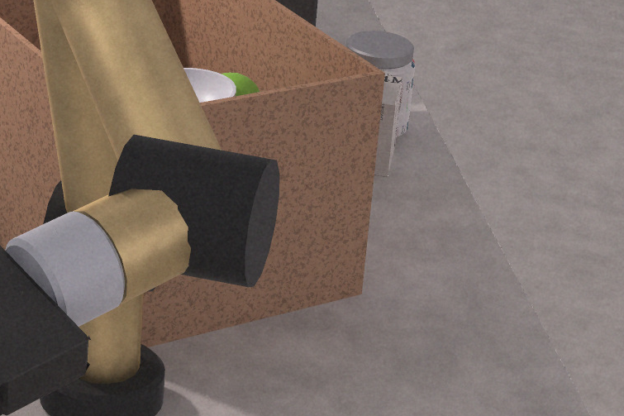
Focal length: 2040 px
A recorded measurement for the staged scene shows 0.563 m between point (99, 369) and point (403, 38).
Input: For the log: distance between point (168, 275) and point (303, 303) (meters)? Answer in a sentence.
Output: The straight-line distance between point (168, 275) and point (303, 303) is 0.56 m.
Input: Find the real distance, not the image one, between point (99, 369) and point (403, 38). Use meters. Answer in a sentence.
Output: As the crow flies, point (99, 369) to point (403, 38) is 0.563 m.
